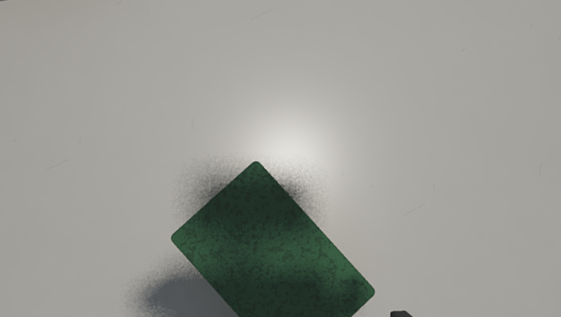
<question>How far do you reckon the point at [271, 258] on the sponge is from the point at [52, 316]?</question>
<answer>15.9 cm</answer>
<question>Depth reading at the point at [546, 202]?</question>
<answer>26.1 cm</answer>
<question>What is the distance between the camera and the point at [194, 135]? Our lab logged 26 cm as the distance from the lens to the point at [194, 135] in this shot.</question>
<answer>26 cm</answer>
